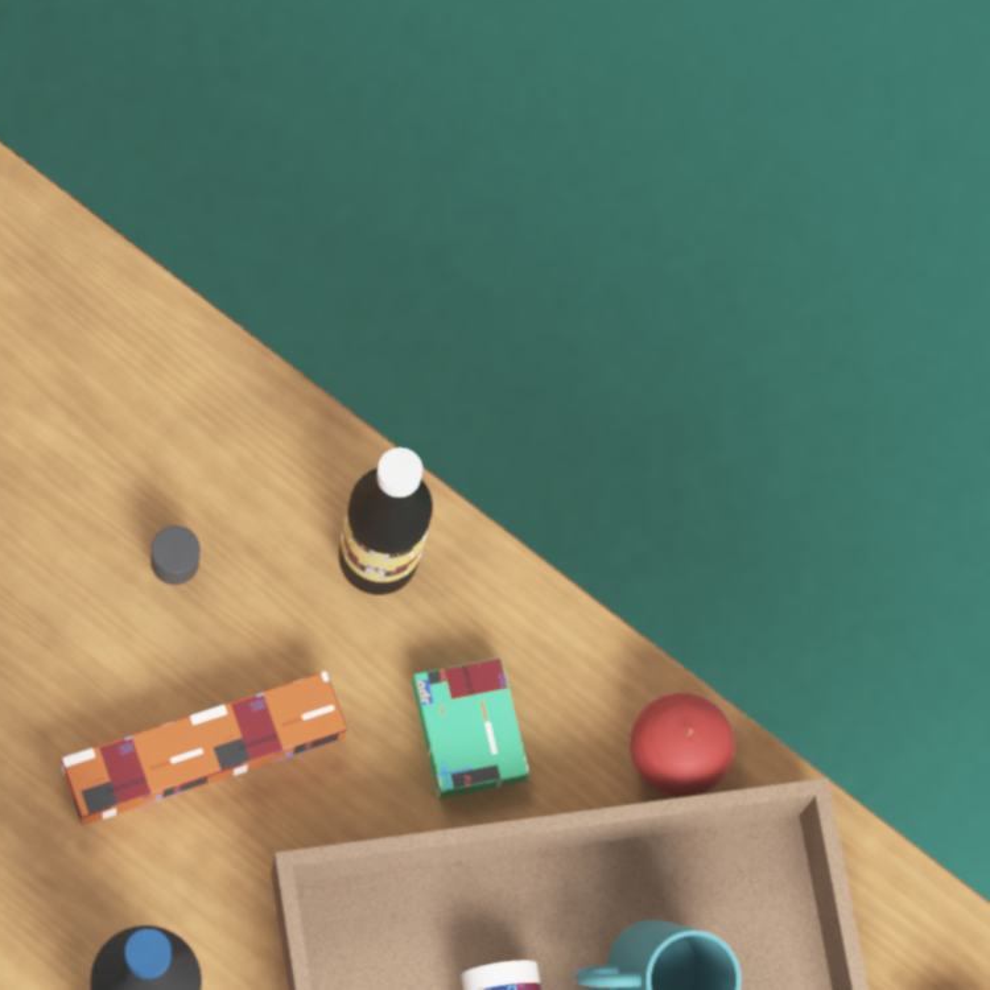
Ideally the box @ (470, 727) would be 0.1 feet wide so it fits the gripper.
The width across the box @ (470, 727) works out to 0.2 feet.
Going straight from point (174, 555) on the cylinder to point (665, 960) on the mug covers 1.5 feet.
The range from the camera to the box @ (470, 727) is 9.9 feet.
